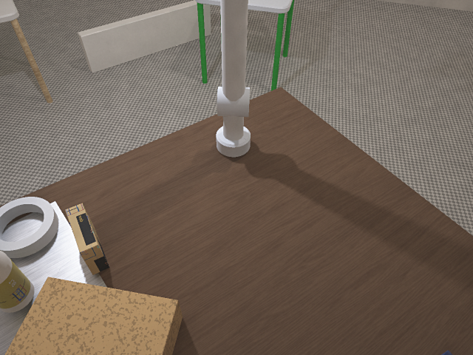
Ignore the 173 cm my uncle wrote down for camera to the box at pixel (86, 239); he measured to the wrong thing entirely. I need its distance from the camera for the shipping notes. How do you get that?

Physical size ≈ 10.9 cm
Edge pixels: (74, 206), (99, 271)
Size in the image = sqrt((99 - 74)^2 + (271 - 206)^2) = 70 px
Focal length ≈ 370 px
Depth = focal length * physical size / size in the image = 370 * 10.9 / 70 = 57.6 cm
